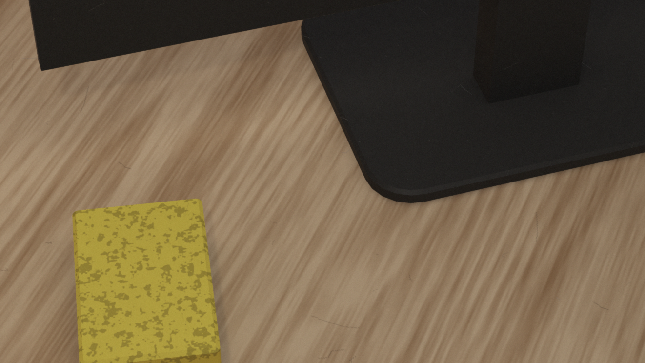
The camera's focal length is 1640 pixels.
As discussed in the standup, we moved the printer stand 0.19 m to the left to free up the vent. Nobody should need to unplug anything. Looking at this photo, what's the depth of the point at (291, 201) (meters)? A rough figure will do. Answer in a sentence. Its depth is about 0.89 m.
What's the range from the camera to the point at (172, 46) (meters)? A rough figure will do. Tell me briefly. Maybe 0.98 m.
